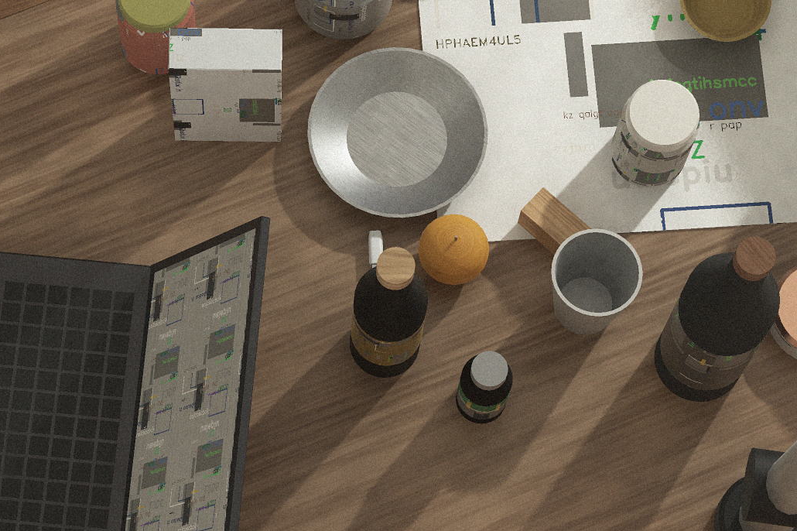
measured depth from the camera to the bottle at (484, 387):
232 cm
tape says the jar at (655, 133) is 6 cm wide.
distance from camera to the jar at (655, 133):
222 cm
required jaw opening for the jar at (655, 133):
6 cm
